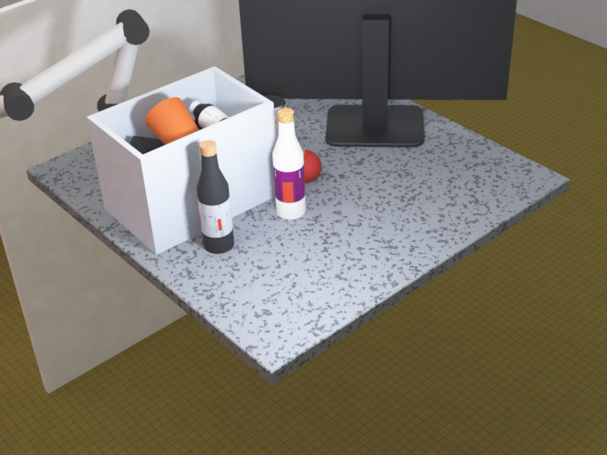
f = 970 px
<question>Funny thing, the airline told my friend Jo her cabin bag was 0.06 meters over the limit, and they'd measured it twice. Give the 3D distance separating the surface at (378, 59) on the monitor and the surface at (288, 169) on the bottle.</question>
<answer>About 0.37 meters, straight-line.</answer>
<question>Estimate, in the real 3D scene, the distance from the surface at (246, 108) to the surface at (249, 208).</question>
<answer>approx 0.2 meters</answer>
